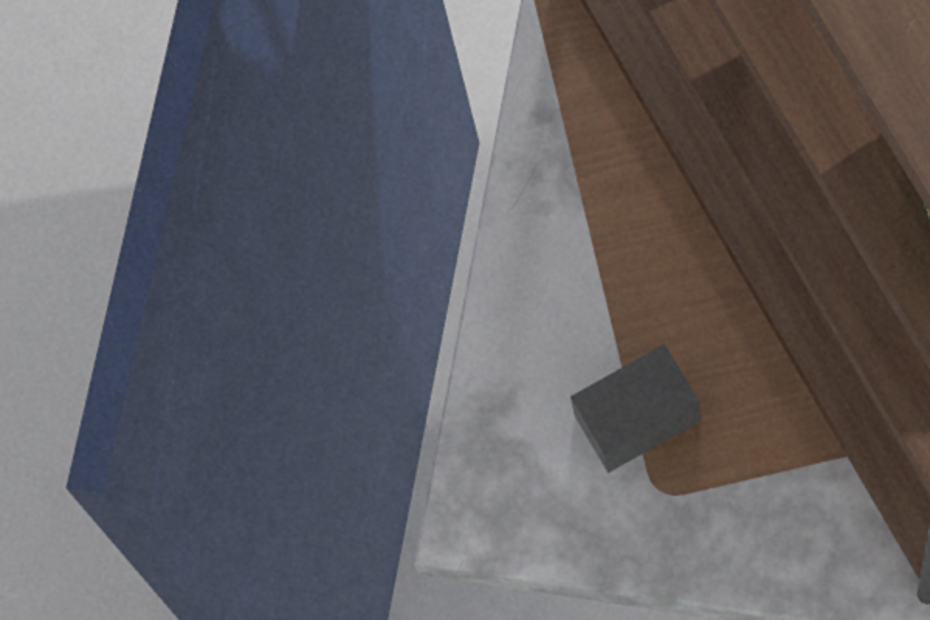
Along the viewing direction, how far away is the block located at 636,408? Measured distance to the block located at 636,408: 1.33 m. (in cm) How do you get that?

Distance = 133.0 cm (from the question)
Answer: 133.0 cm
